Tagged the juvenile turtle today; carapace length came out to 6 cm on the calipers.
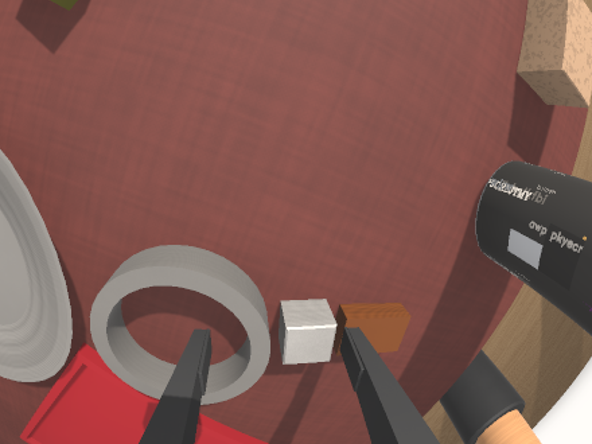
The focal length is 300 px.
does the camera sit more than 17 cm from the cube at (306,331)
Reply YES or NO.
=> NO
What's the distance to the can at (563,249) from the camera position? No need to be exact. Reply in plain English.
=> I'd estimate 10 cm.
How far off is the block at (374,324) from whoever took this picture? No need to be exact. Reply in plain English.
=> 16 cm, roughly.
